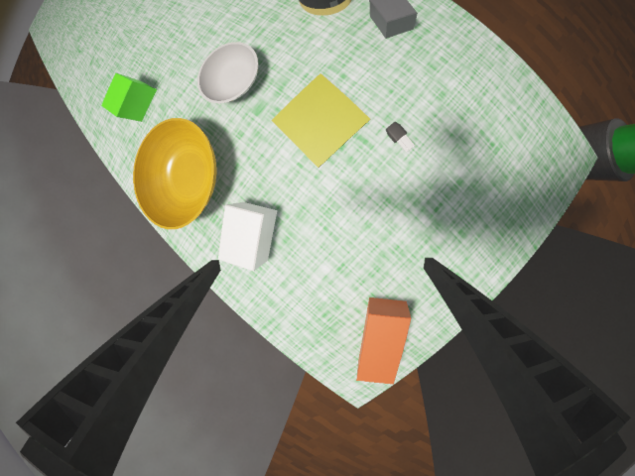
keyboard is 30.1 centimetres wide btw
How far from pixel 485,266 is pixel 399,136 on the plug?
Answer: 18 centimetres.
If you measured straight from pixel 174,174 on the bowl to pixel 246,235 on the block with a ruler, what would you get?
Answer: 15.4 centimetres.
